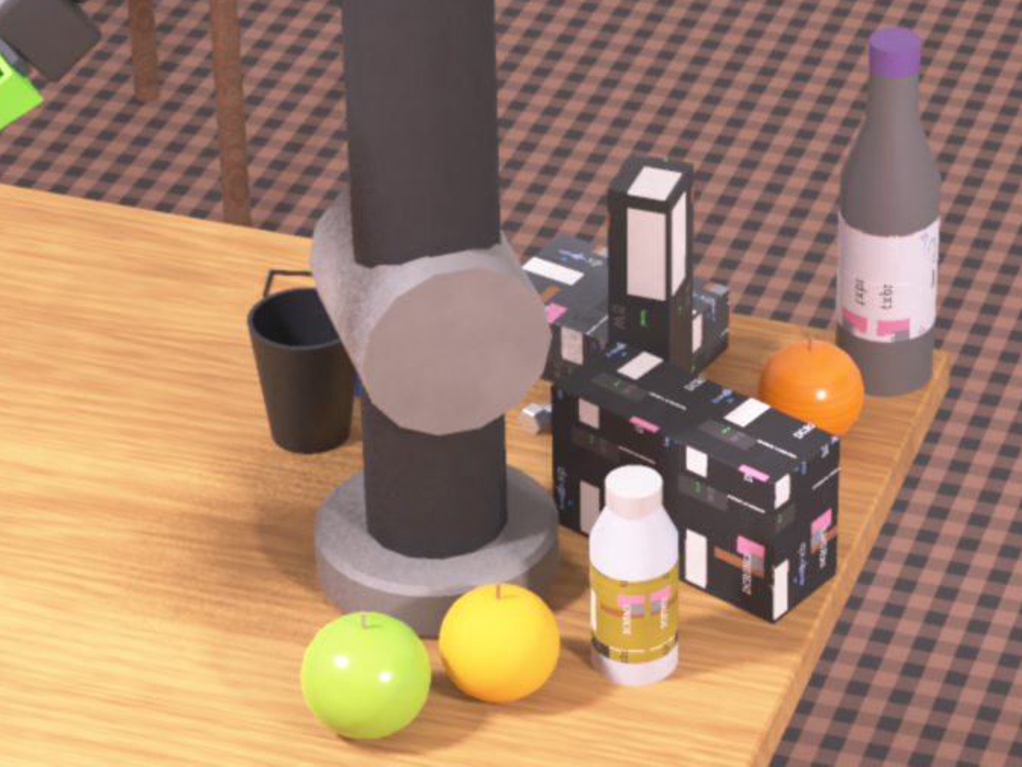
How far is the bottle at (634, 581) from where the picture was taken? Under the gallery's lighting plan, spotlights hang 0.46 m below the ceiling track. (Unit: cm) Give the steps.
Real size ≈ 4.6 cm
Opposite edges: (590, 575), (677, 575)
Apparent size = 677 - 590 = 87 px
Focal length ≈ 4020 px
Depth = focal length * real size / apparent size = 4020 * 4.6 / 87 = 212.6 cm
